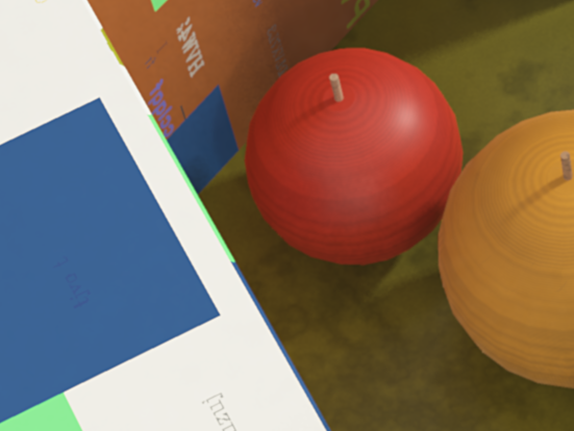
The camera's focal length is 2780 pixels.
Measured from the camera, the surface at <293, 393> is 47.4 centimeters away.
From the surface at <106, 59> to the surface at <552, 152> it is 26.4 centimeters.
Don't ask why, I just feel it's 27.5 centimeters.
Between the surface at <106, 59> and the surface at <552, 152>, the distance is 26.4 centimeters.
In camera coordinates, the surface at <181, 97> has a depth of 82.6 centimeters.
